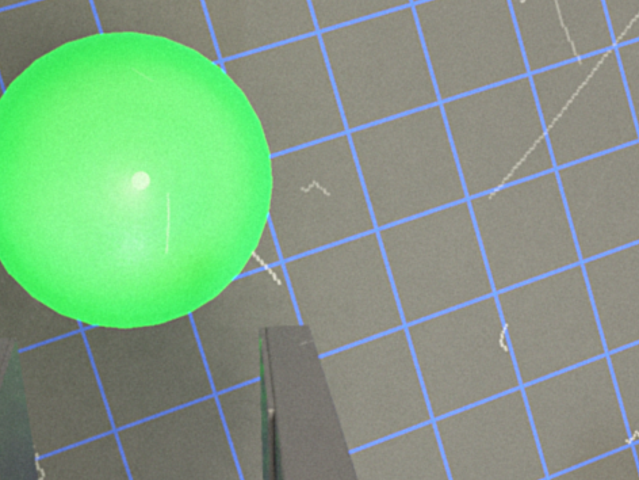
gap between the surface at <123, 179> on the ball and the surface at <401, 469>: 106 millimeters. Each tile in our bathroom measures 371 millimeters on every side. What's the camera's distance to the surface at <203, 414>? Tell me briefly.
That's 198 millimeters.

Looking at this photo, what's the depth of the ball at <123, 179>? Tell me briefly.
It's 139 millimeters away.

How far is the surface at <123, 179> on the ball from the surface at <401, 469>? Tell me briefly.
You said it's 106 millimeters.

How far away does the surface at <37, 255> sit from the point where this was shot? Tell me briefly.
That's 144 millimeters.

